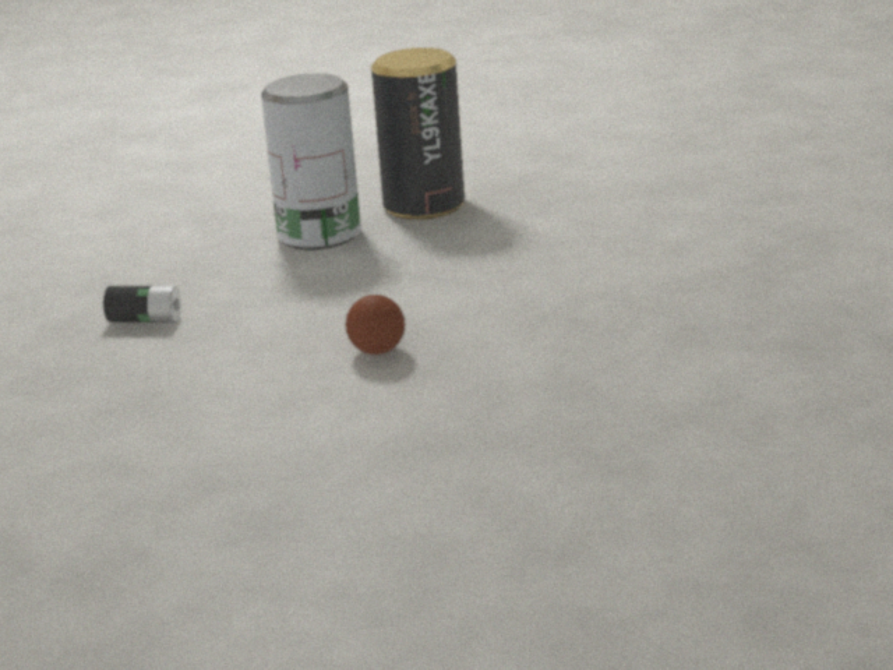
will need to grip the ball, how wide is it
Around 1.5 inches across.
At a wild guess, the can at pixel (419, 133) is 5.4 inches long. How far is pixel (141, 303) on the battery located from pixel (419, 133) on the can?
Looks like 10.4 inches.
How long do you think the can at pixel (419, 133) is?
Roughly 5.2 inches.
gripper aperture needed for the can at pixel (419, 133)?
Just about 2.5 inches.
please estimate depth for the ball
Looks like 43.4 inches.
